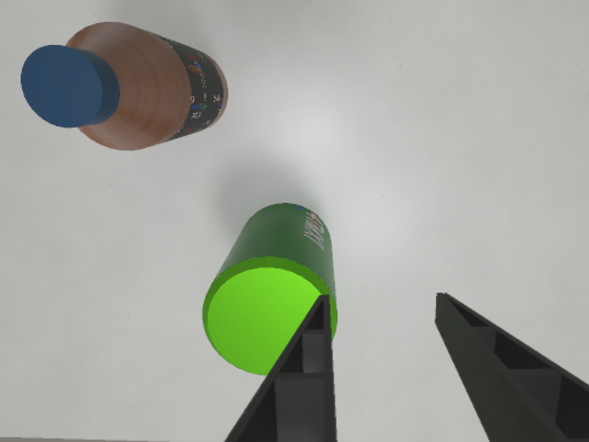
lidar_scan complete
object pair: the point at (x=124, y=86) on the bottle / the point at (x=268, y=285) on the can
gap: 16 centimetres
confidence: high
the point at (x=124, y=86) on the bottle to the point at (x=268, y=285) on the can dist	16 centimetres
